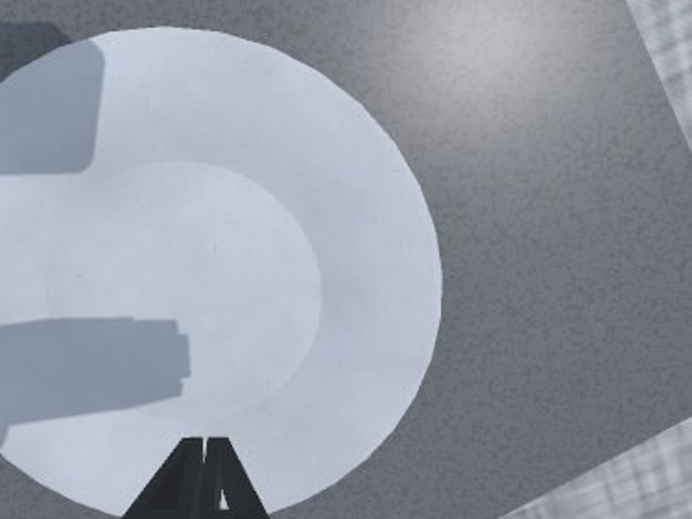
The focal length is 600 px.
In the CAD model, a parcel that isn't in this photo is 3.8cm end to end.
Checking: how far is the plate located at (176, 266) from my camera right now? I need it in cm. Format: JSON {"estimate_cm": 19.6}
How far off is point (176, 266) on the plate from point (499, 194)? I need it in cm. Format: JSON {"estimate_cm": 10.9}
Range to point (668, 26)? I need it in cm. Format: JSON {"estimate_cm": 20.4}
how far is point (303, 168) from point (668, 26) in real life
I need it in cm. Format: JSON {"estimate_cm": 11.6}
